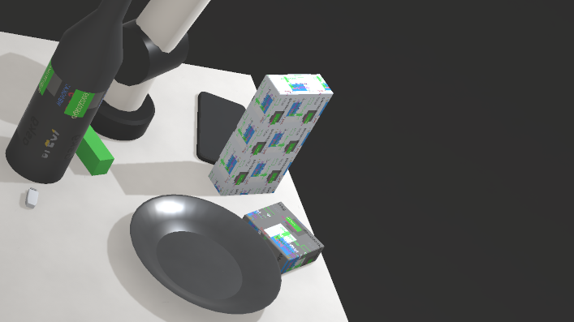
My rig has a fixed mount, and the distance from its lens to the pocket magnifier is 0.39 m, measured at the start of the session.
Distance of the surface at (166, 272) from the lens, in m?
Roughly 2.68 m from the viewpoint.
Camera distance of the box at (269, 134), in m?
2.8 m from the camera.
